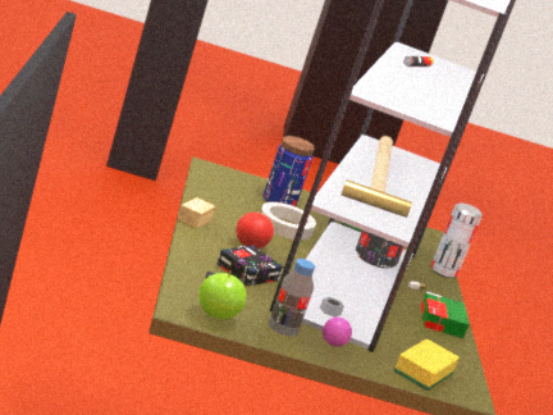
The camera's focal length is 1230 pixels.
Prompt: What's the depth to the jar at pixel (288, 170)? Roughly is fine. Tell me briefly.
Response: It's roughly 2.3 m from the lens.

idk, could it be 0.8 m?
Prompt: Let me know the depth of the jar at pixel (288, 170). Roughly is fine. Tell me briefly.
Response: Approximately 2.3 m.

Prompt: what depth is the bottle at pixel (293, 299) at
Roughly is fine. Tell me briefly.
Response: The depth is 1.9 m.

